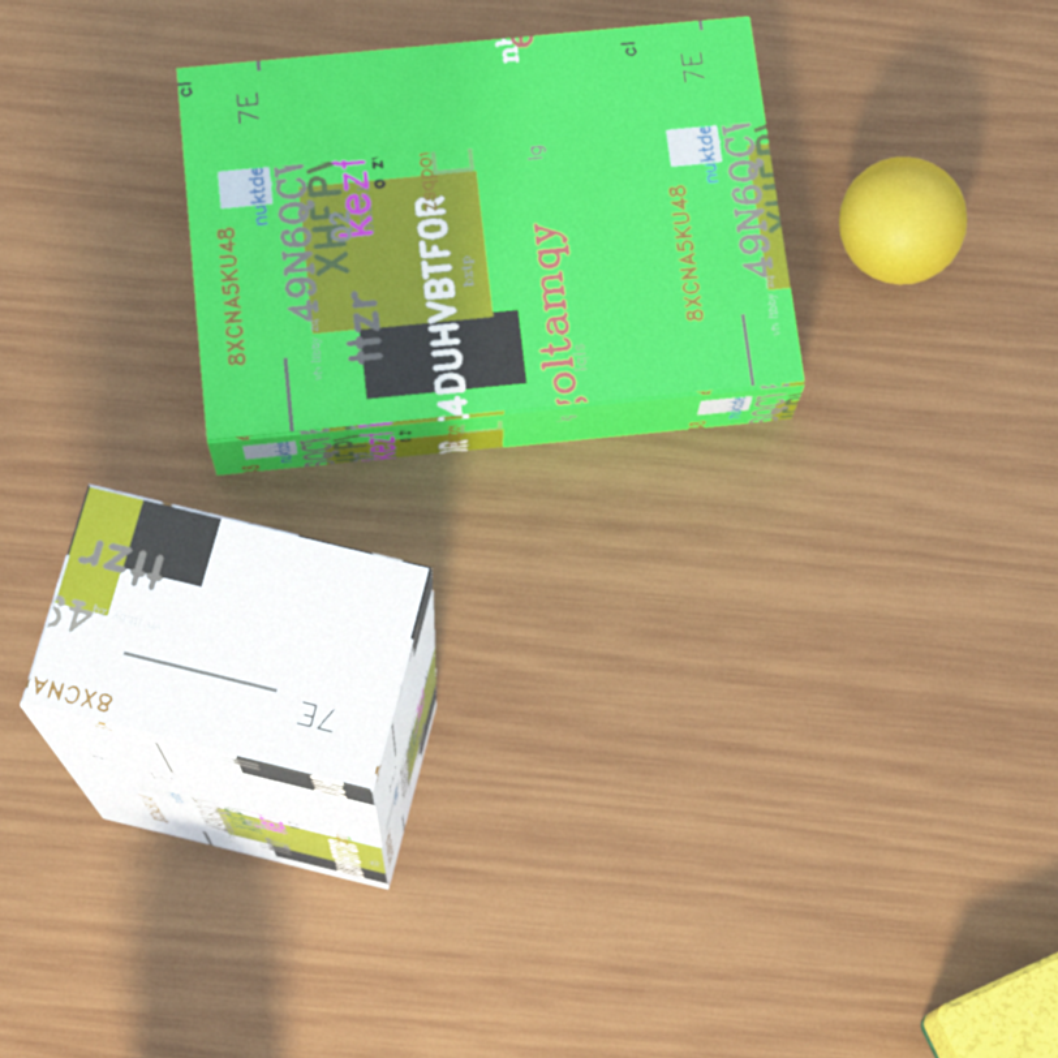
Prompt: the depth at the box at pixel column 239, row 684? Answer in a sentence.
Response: In camera coordinates, the box at pixel column 239, row 684 has a depth of 66.9 cm.

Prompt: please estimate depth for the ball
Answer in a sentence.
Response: In camera coordinates, the ball has a depth of 84.4 cm.

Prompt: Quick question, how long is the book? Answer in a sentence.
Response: The true length of the book, not its pixel size, is 19.5 cm.

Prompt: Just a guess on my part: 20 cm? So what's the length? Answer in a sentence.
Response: The overall length of the book works out to 19.5 cm.

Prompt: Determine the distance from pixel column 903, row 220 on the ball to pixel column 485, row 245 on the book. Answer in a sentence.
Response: Going straight from pixel column 903, row 220 on the ball to pixel column 485, row 245 on the book covers 13.8 cm.

